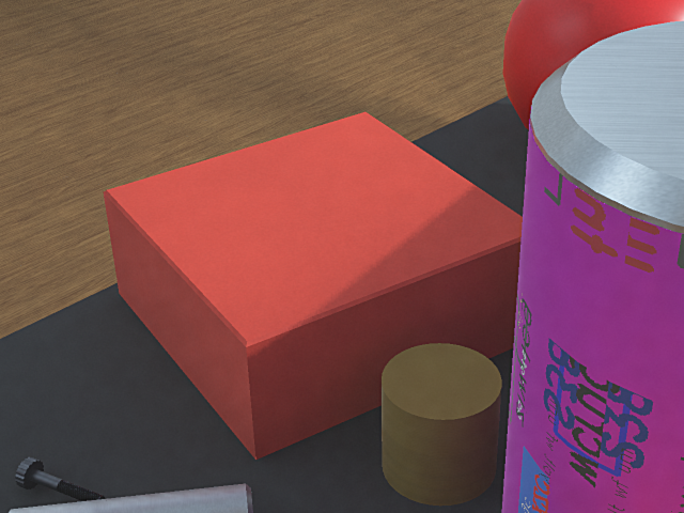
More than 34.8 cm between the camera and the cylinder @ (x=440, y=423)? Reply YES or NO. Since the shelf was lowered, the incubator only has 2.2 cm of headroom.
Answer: NO
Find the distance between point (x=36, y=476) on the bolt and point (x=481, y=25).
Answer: Straight line: 238.5 cm.
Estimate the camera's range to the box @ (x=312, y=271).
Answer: Somewhere near 28.4 cm.
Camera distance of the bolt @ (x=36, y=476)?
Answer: I'd say 27.1 cm.
